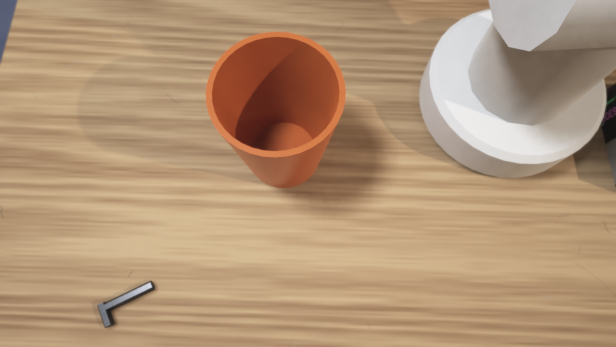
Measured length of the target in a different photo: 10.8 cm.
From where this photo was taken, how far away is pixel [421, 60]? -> The camera is 32.1 cm from pixel [421, 60].
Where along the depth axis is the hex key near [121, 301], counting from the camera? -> That's 26.4 cm.
